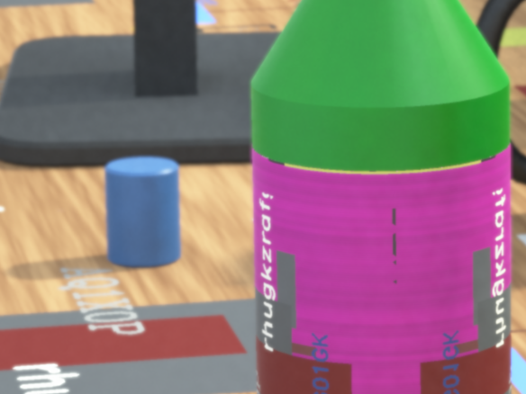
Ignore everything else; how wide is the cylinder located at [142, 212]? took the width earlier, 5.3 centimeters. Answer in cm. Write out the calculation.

Real size = 5.3 cm (your figure)
Answer: 5.3 cm
